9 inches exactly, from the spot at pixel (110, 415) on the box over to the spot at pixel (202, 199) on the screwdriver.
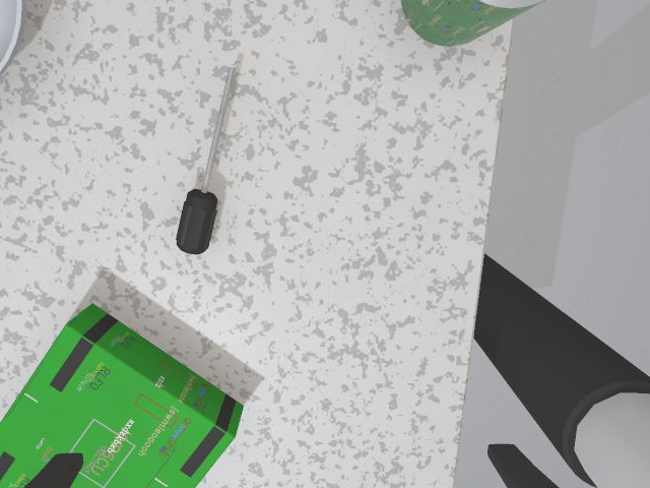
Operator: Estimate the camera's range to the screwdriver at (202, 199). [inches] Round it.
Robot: 19
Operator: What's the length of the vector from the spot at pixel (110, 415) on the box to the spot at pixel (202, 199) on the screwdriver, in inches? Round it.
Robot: 9
